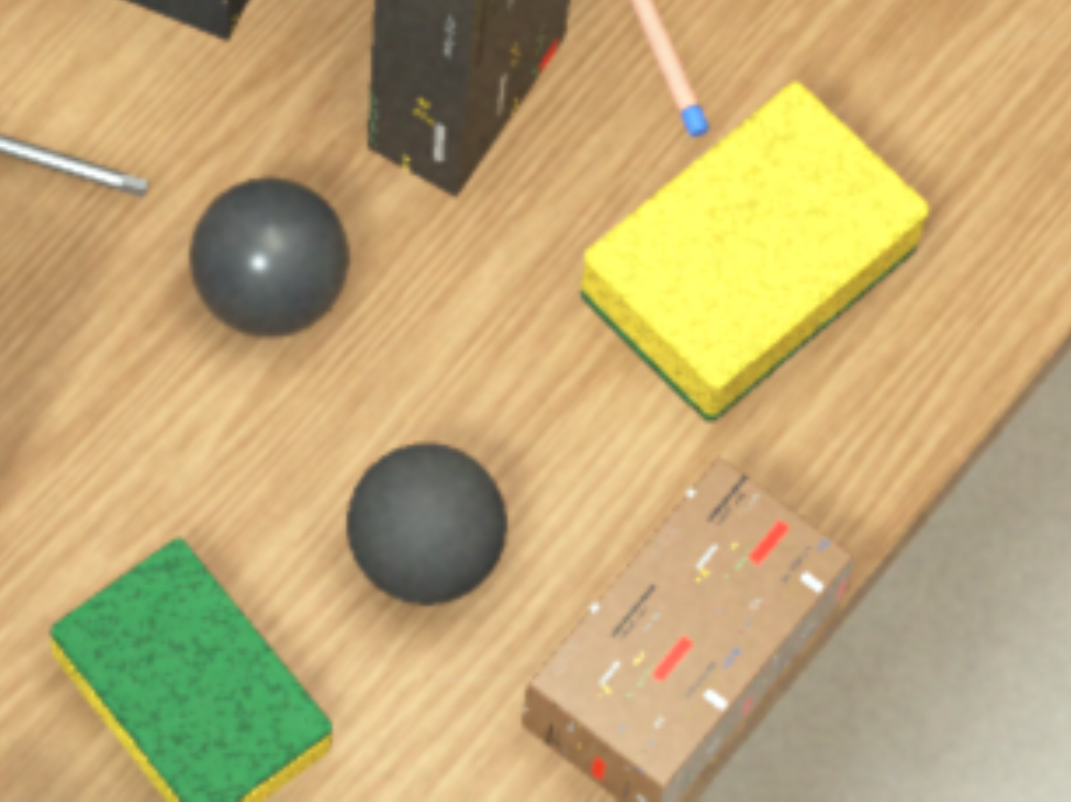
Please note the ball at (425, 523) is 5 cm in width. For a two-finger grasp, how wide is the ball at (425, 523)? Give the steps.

Real size ≈ 5.0 cm (from the question)
So the width is 5.0 cm.
